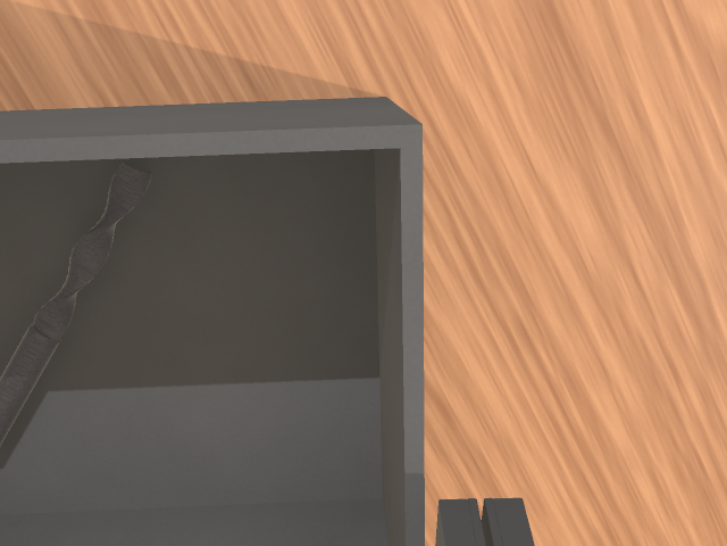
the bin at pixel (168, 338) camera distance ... 7.1 inches.
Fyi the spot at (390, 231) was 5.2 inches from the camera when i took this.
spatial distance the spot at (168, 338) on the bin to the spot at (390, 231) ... 3 inches.
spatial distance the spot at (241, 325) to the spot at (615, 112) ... 4 inches.
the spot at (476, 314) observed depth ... 7.4 inches.
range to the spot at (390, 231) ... 5.2 inches.
